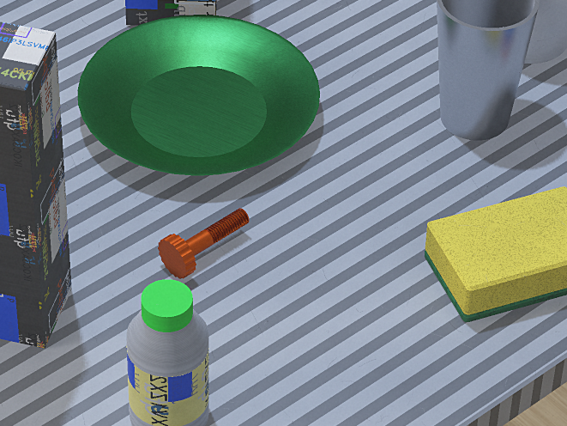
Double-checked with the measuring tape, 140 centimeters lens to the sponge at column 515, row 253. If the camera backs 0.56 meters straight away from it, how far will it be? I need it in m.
1.96 meters

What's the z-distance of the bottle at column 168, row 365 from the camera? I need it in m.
1.28 meters

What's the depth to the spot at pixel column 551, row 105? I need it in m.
1.55 meters

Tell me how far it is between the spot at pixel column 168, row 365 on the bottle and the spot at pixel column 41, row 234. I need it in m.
0.11 meters

